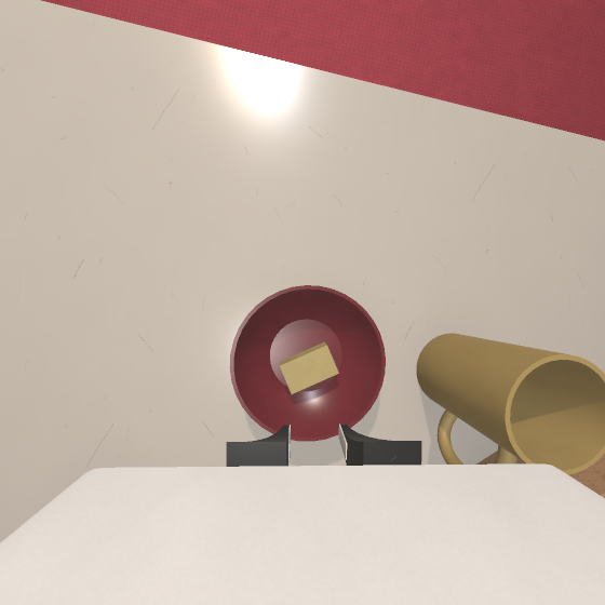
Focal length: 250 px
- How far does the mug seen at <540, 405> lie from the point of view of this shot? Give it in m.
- 0.19 m
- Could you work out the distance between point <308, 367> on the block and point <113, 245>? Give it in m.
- 0.2 m
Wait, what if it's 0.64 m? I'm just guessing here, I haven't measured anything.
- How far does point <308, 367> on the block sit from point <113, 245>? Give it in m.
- 0.2 m
